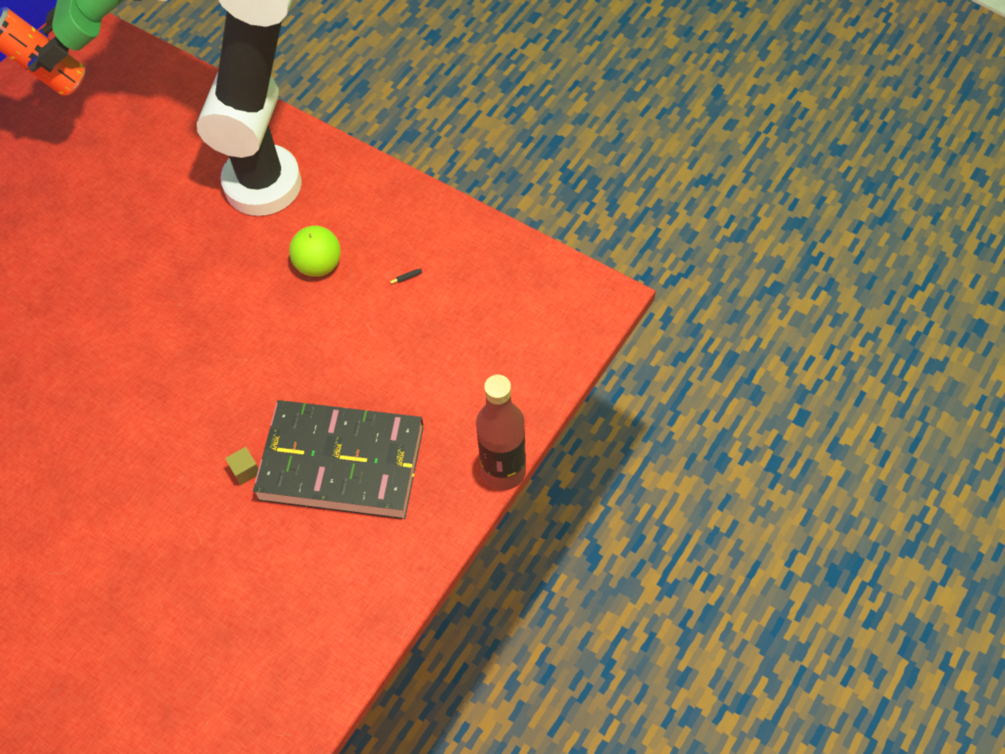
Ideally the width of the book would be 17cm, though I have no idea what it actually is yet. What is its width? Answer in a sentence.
The book has a width of 14cm.
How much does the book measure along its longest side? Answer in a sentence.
The overall length of the book works out to 20cm.
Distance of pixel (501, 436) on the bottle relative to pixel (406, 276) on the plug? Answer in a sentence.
From pixel (406, 276) on the plug to pixel (501, 436) on the bottle it is 39cm.
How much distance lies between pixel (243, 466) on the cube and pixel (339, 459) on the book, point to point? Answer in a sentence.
The distance from pixel (243, 466) on the cube to pixel (339, 459) on the book is 13cm.
